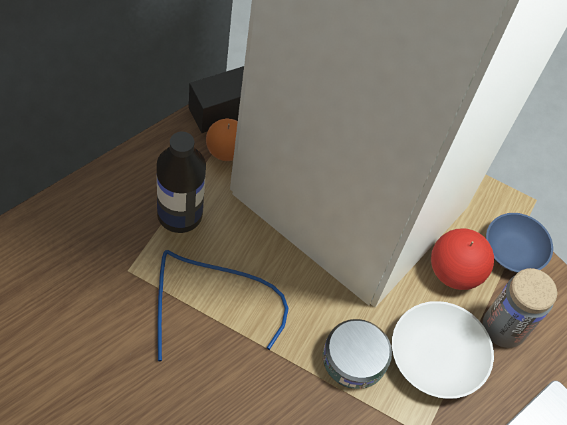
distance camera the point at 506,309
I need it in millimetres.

1182

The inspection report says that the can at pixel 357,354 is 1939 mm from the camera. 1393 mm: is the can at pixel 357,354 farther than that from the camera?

yep

